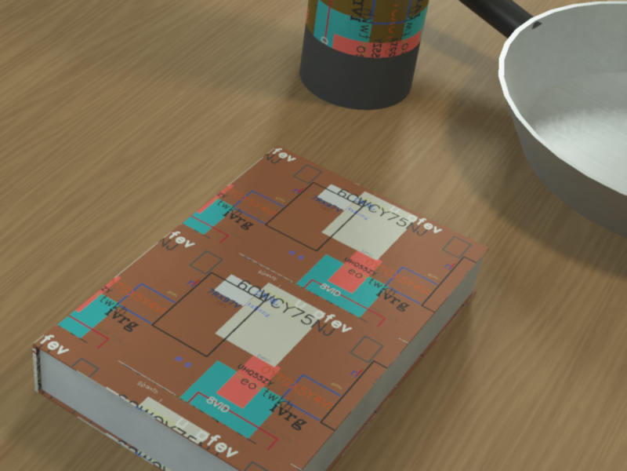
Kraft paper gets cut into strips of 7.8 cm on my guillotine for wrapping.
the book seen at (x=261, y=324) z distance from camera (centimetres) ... 54.6
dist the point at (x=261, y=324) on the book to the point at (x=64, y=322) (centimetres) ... 9.1
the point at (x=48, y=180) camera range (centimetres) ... 65.8
